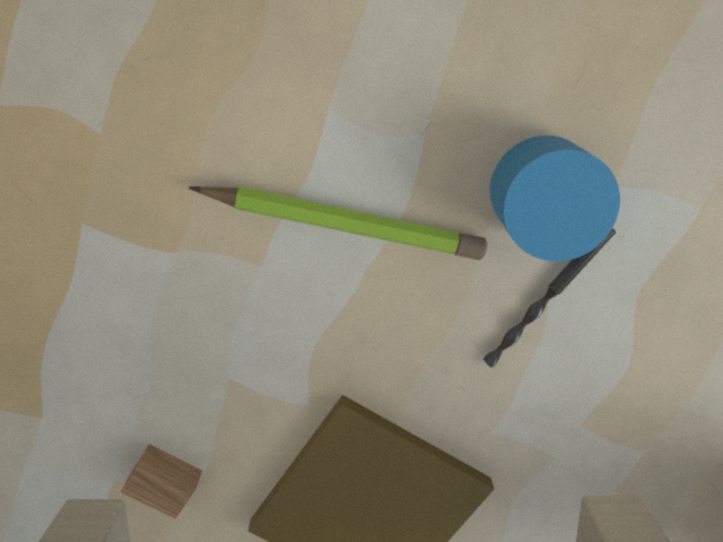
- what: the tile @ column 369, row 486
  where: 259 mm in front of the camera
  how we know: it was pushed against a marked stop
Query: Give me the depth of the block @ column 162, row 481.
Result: 253 mm
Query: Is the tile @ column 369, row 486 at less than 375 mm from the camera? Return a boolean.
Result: True
